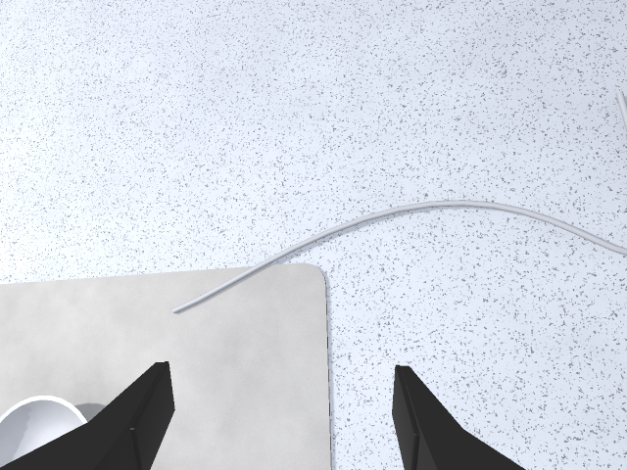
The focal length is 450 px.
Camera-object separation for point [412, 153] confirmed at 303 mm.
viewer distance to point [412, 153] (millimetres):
303
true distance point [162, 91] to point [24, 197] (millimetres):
146
